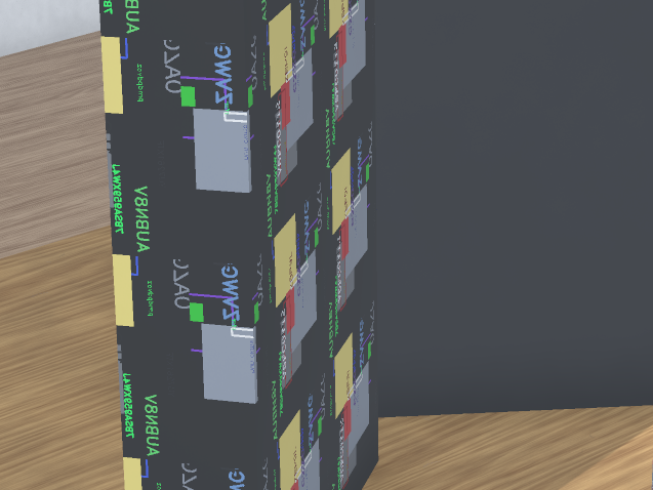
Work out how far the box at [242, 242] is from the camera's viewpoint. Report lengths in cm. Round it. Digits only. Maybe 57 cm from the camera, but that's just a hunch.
90

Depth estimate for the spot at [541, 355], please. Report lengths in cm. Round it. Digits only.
118

